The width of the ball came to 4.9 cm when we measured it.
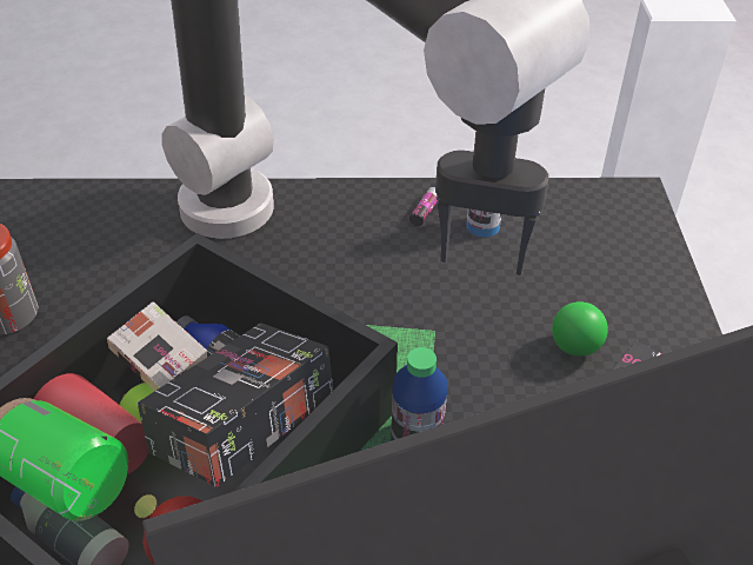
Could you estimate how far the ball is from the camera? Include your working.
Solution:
True size ≈ 4.9 cm (as stated)
Edges: (552, 329), (606, 329)
Size in the image = 606 - 552 = 54 px
Focal length ≈ 900 px
Depth = focal length × true size / size in the image = 900 × 4.9 / 54 = 81.7 cm
